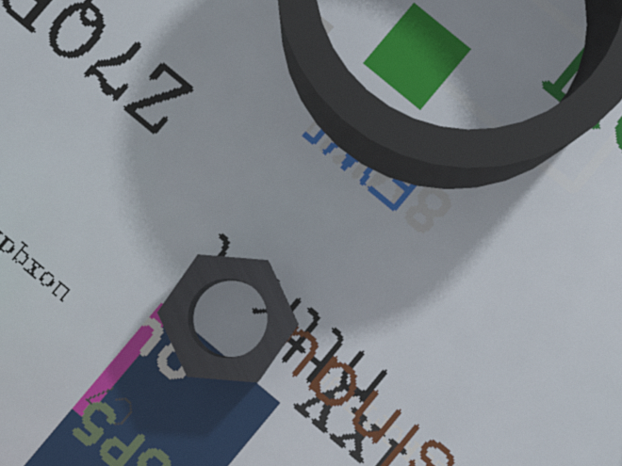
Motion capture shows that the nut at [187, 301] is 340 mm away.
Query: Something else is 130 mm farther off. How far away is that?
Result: 470 mm
